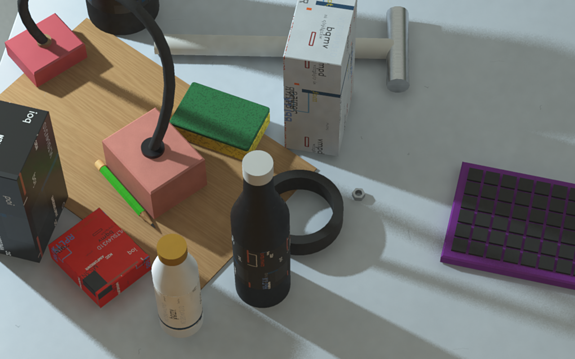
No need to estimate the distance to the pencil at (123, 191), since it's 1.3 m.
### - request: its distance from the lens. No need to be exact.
1.3 m from the camera.

